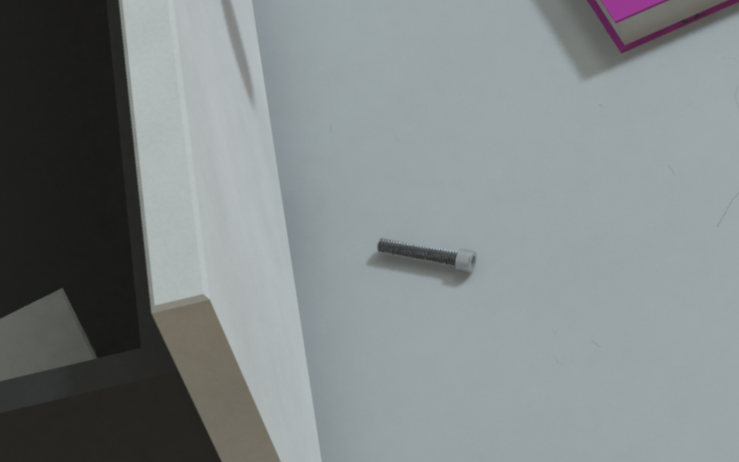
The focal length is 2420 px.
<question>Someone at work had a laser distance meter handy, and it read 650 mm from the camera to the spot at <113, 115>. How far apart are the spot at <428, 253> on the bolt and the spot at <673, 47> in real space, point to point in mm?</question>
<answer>It comes to 91 mm.</answer>
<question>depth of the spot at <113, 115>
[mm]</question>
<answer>I'll go with the given 650 mm.</answer>
